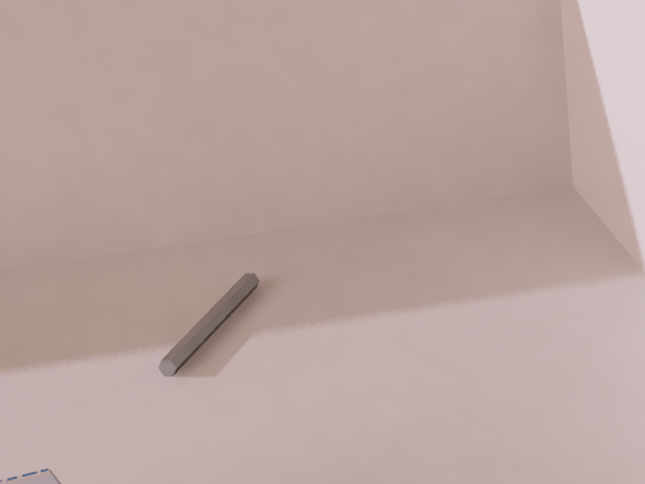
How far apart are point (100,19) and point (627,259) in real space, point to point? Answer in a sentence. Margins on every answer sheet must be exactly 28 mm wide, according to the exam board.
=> It's about 138 mm.
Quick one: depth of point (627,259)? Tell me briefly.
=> Depth: 591 mm.
